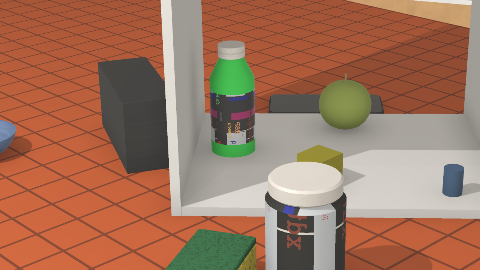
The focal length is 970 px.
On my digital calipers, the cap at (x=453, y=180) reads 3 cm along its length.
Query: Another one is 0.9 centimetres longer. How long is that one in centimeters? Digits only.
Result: 3.9
